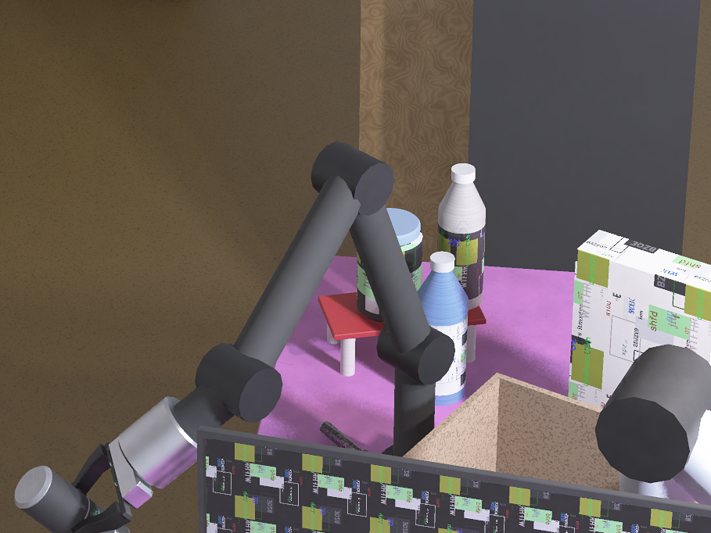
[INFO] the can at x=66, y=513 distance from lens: 3.4 m
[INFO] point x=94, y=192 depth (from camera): 6.1 m
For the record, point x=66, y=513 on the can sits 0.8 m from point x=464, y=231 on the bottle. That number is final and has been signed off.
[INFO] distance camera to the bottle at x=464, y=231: 3.9 m
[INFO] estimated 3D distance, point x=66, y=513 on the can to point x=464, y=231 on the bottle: 0.8 m
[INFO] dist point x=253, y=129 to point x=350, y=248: 0.5 m
